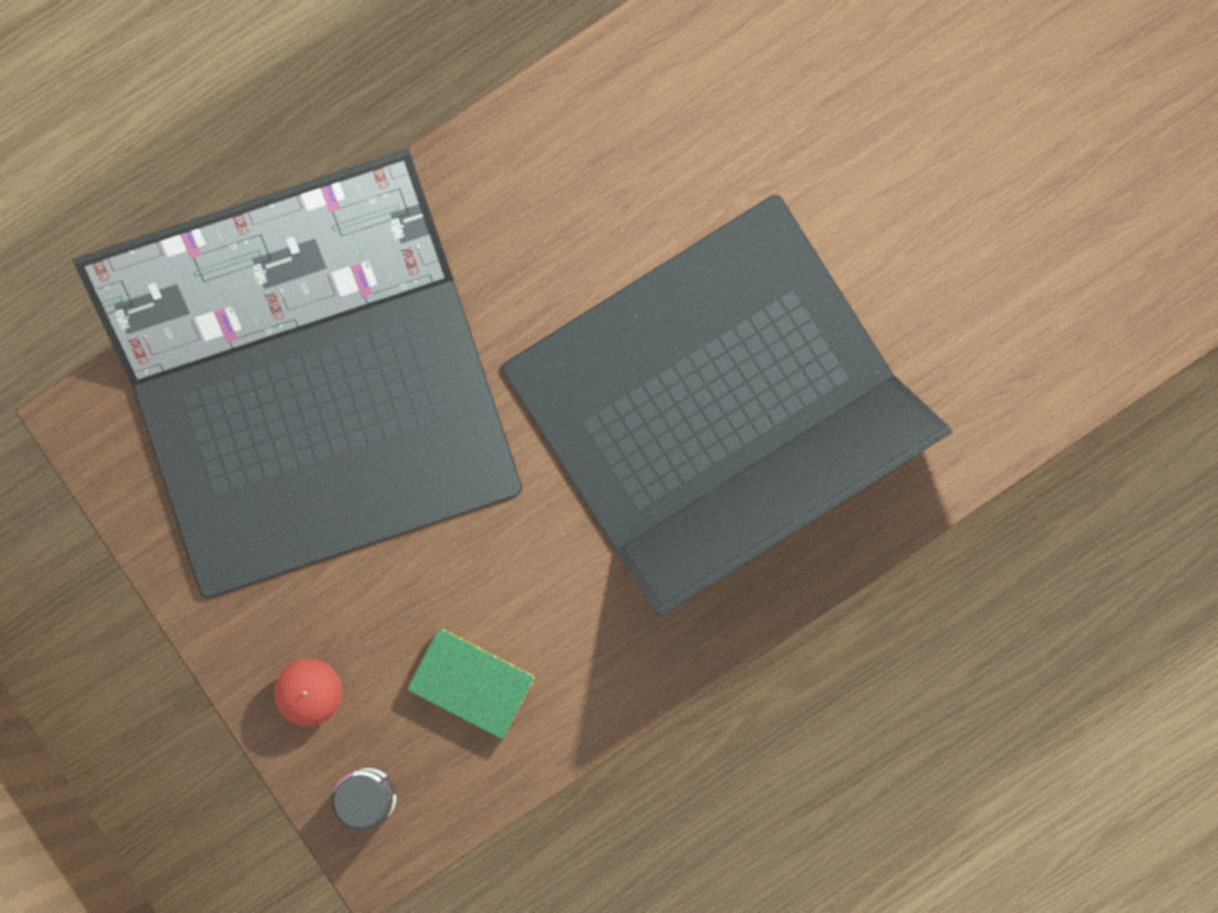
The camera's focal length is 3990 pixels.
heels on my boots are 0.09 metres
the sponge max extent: 0.11 metres
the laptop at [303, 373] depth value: 4.22 metres
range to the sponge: 4.19 metres
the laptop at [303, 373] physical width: 0.36 metres
